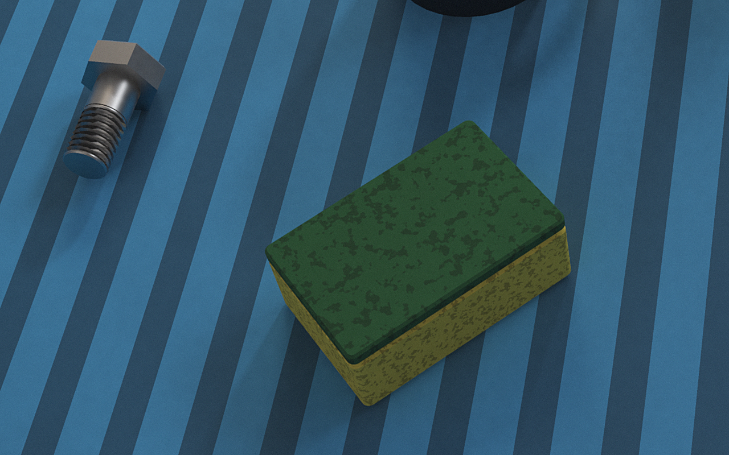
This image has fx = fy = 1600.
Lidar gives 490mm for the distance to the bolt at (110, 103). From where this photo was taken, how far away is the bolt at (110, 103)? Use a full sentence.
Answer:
The camera is separated from the bolt at (110, 103) by 490mm.
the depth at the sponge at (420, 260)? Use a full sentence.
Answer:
Seen from the camera, the sponge at (420, 260) lies at a depth of 425mm.
